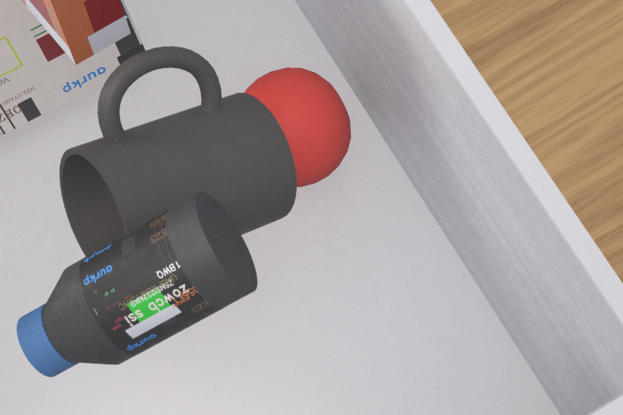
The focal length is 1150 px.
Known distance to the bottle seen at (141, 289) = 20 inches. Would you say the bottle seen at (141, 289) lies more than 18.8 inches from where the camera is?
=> Yes
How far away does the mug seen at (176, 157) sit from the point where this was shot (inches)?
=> Approx. 22.4 inches
